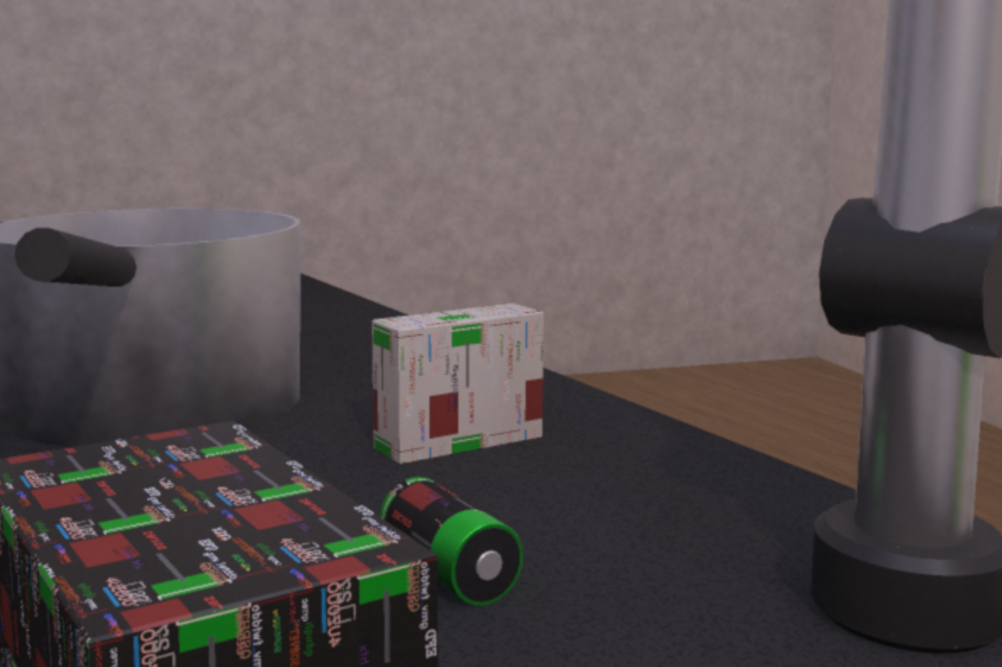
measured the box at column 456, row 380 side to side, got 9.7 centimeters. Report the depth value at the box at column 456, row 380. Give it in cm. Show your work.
Real span = 9.7 cm (as stated)
Opposite edges: (374, 393), (540, 373)
Span in pixels = √((540 − 374)² + (393 − 373)²) = 167 px
Focal length ≈ 1130 px
Distance from the camera = focal length × real span ÷ span in pixels = 1130 × 9.7 ÷ 167 = 65.6 cm
